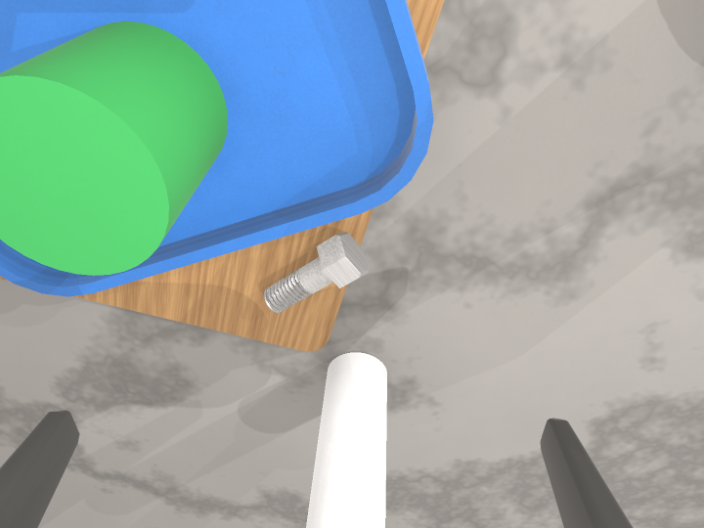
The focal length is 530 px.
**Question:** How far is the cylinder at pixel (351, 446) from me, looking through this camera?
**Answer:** 17.4 centimeters.

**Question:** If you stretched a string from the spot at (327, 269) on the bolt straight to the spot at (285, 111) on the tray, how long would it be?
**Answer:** 4.9 centimeters.

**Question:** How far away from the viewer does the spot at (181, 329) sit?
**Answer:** 21 centimeters.

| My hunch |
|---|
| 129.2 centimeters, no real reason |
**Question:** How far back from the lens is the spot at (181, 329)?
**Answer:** 21 centimeters.

